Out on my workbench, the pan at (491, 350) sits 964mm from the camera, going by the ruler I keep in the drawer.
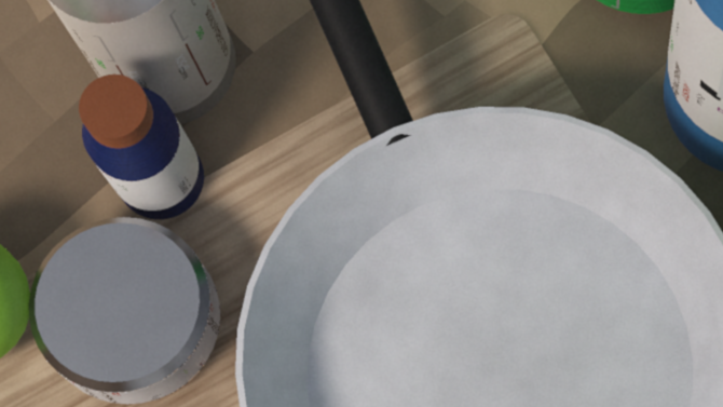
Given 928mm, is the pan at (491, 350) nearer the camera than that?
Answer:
No
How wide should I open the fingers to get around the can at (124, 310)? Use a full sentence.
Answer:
In reality, the can at (124, 310) is 97mm wide.
